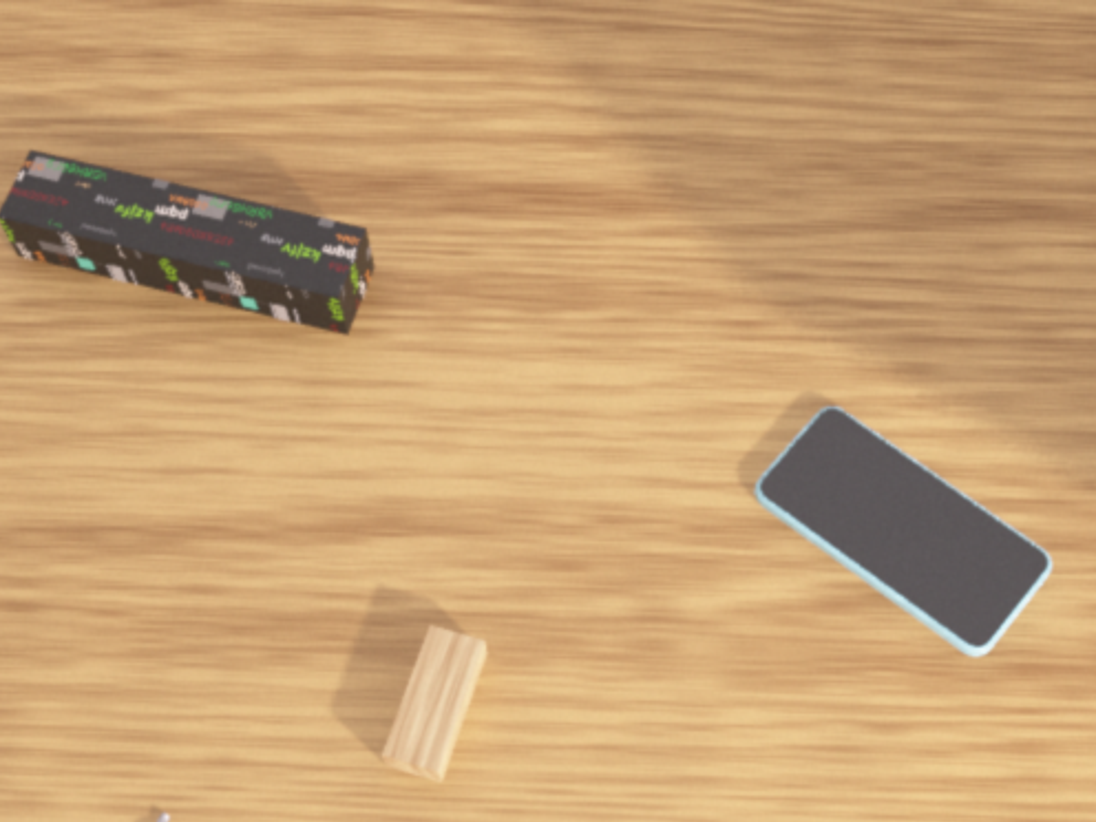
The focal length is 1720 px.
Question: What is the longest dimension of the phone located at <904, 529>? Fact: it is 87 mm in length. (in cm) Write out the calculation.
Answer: Real size = 8.7 cm, as given
So the length is 8.7 cm.
